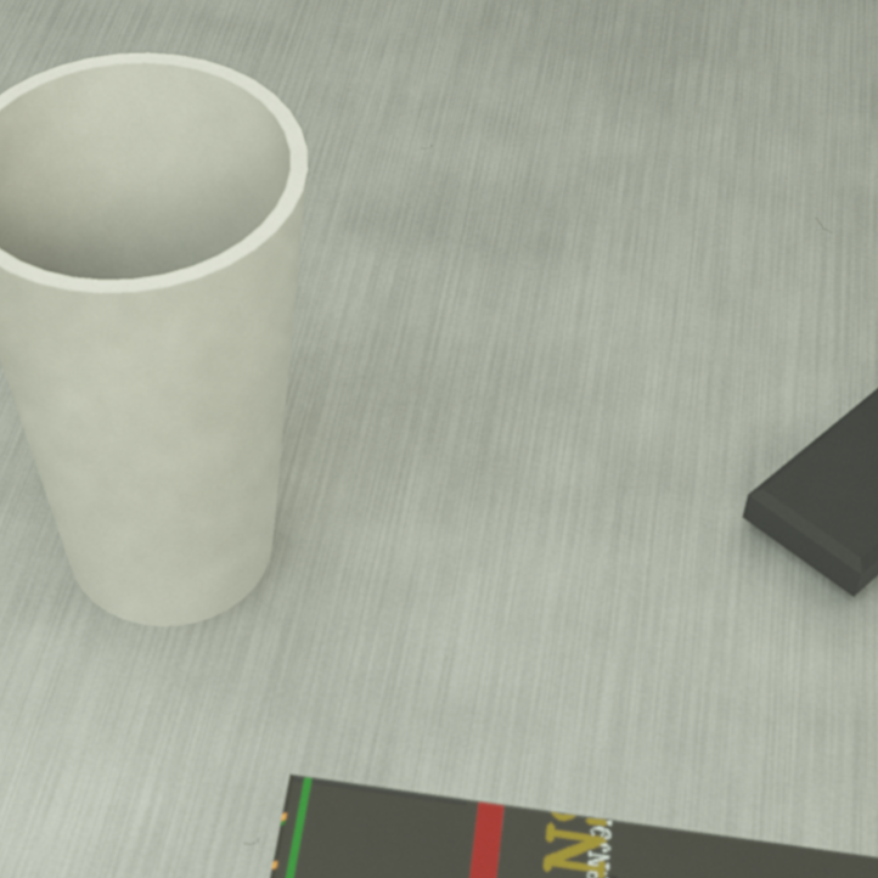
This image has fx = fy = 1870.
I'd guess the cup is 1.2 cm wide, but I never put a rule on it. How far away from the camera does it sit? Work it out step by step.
Physical size ~ 5.8 cm
Edges: (8, 385), (296, 287)
Size in the image = sqrt((296 - 8)**2 + (385 - 287)**2) = 304 px
Distance from the camera = focal length * physical size / size in the image = 1870 * 5.8 / 304 = 35.7 cm
